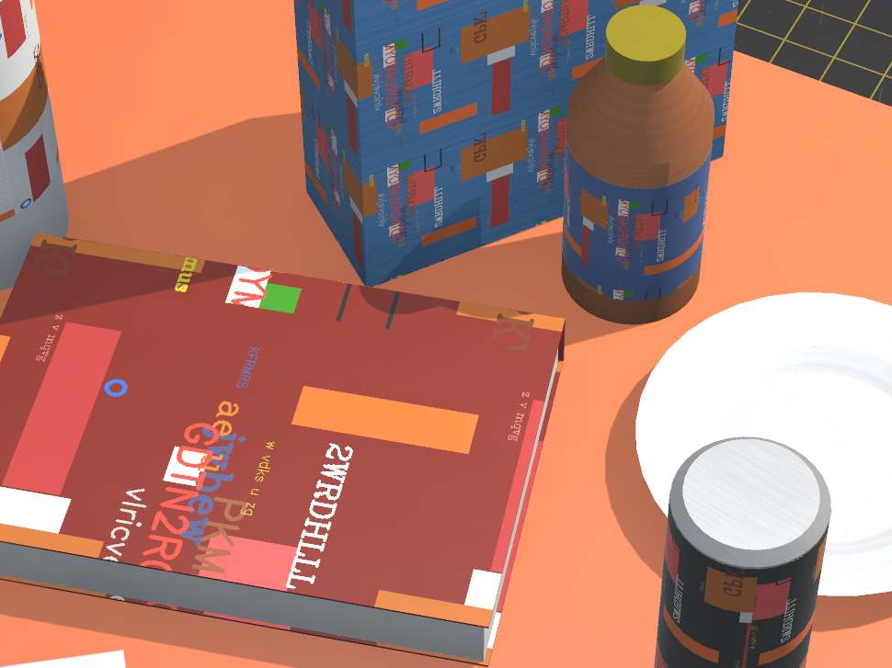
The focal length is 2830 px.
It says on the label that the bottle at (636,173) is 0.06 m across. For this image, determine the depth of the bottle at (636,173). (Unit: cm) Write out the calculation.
Actual size = 6.0 cm, as given
Edge pixels: (565, 161), (709, 168)
Size in the image = sqrt((709 - 565)^2 + (168 - 161)^2) = 144 px
Depth = focal length * actual size / size in the image = 2830 * 6.0 / 144 = 117.9 cm
